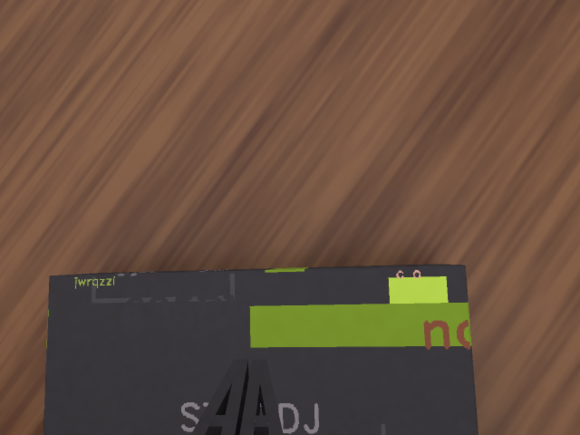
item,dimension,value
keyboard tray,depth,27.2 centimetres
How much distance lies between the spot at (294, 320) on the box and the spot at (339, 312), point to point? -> roughly 1.6 centimetres
